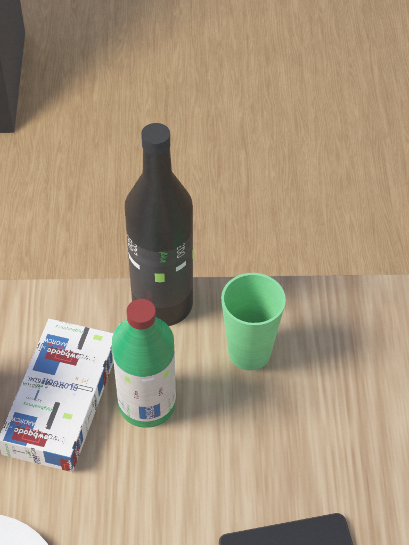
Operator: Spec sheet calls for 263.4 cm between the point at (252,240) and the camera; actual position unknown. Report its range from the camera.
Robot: ~230.4 cm
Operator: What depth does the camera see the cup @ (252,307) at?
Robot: ~133 cm
